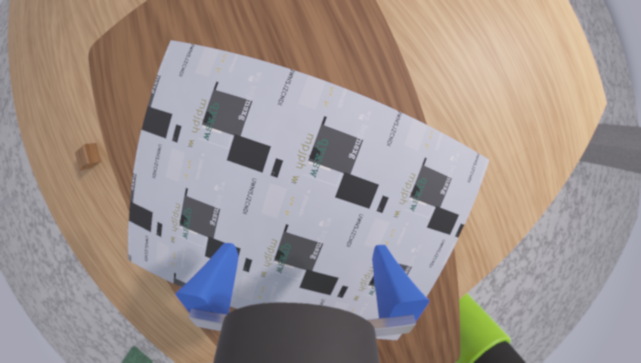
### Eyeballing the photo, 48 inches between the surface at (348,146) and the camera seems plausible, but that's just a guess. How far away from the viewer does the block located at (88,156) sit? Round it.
around 6 inches

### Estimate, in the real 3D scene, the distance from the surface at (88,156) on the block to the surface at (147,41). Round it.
around 4 inches

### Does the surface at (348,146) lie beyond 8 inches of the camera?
no

